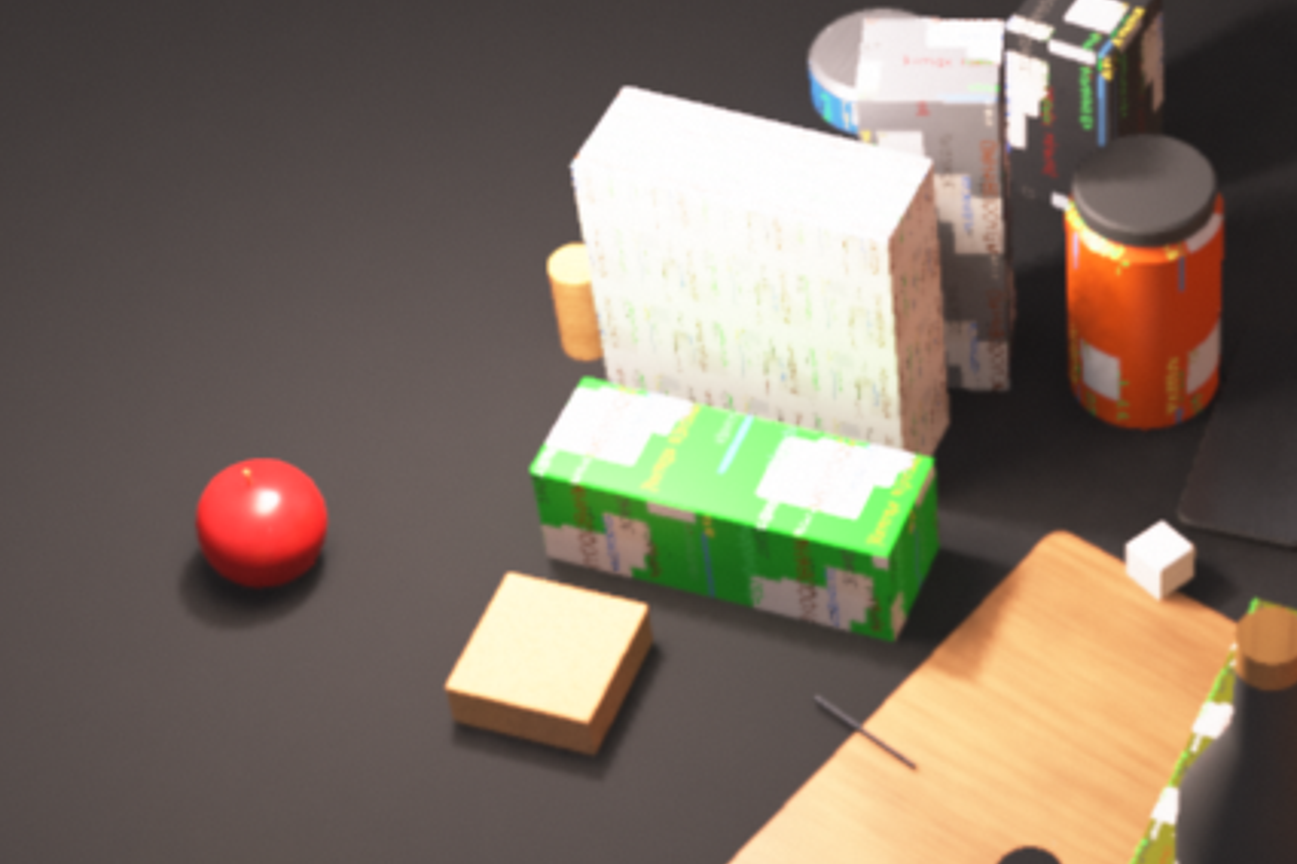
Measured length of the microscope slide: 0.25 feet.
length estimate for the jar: 0.5 feet
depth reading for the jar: 5.8 feet
